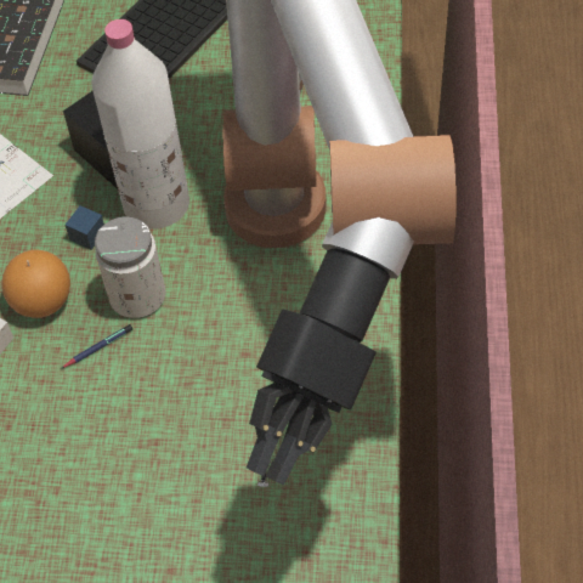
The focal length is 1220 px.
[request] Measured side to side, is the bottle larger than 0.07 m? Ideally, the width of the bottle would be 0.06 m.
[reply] yep
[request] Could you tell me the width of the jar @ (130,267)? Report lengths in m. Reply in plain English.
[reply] Maybe 0.07 m.
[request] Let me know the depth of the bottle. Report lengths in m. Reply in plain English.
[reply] Its depth is about 1.41 m.
